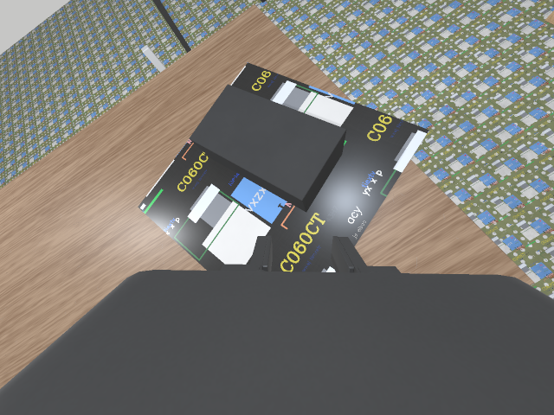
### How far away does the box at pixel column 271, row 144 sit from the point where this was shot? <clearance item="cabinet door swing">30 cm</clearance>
32 cm

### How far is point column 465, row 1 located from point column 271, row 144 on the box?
217 cm

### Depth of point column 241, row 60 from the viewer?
49 cm

